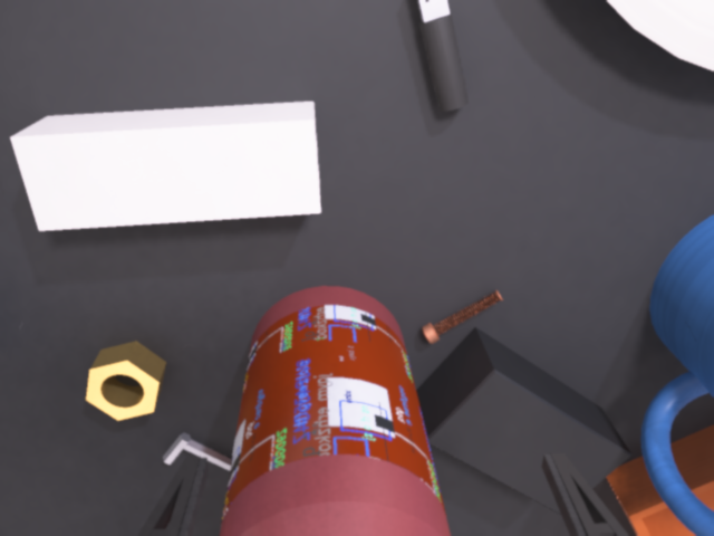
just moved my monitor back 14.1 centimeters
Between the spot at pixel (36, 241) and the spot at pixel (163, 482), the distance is 12.4 centimeters.
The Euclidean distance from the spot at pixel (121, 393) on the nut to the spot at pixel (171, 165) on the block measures 11 centimeters.
